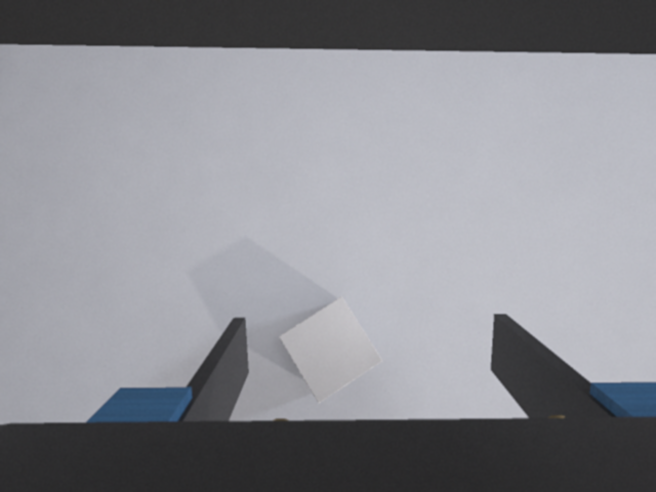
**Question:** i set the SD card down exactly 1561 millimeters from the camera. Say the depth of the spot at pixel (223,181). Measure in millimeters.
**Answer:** 283 millimeters

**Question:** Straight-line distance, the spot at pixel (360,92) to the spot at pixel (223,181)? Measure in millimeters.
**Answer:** 123 millimeters

